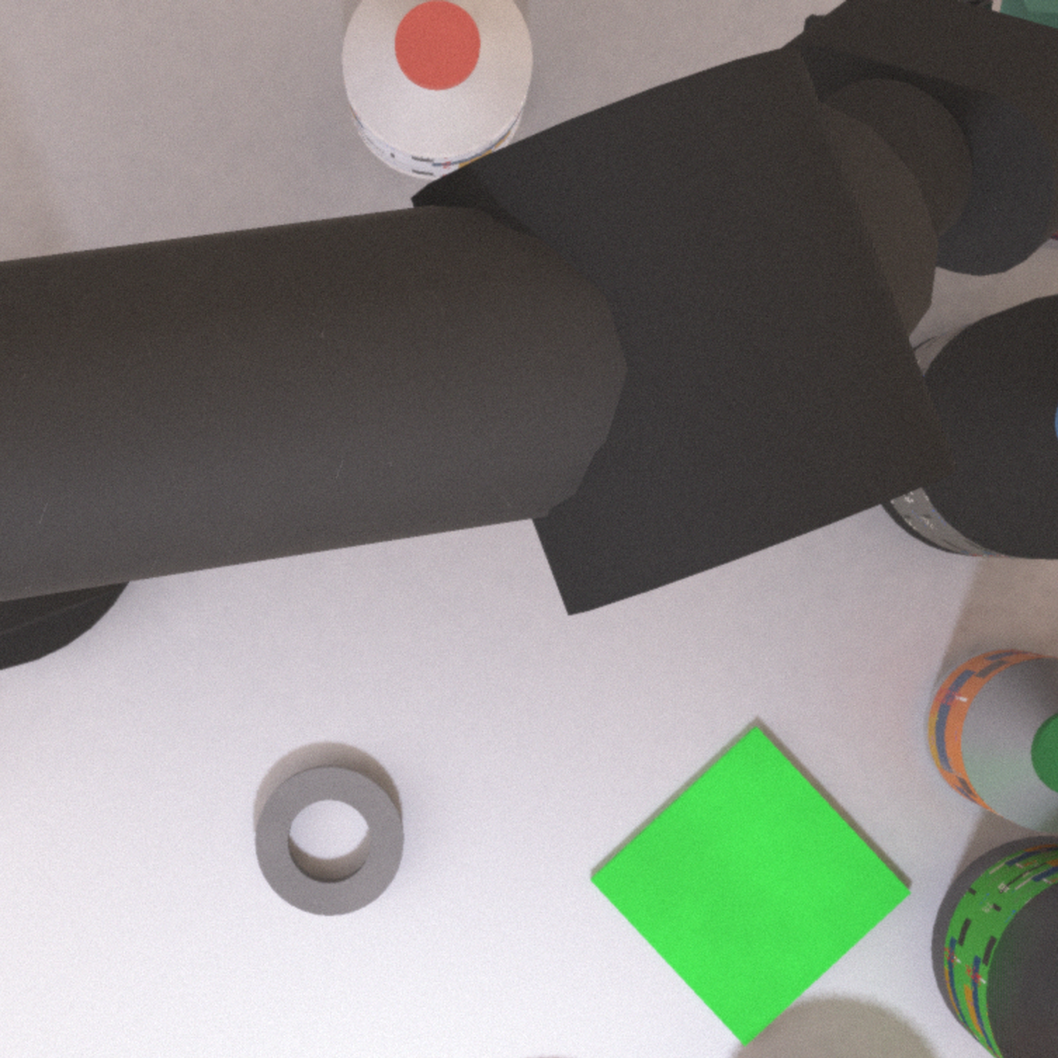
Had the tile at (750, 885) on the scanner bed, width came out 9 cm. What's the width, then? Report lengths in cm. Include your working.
Actual span ≈ 9.0 cm (from the question)
No estimate is needed, so the answer is 9.0 cm.
